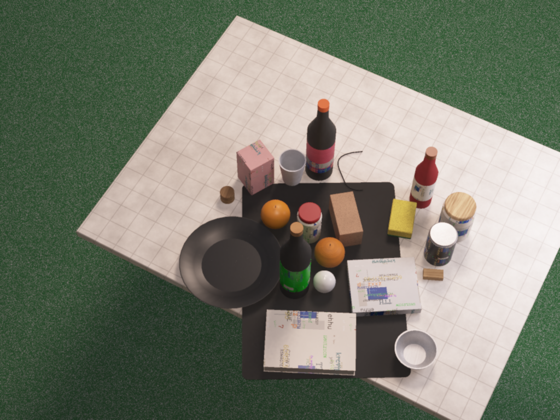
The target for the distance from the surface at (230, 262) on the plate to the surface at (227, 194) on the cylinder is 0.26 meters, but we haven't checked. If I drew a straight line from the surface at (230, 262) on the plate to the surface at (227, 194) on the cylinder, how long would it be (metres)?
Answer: 0.19
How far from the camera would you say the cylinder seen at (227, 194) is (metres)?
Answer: 2.72
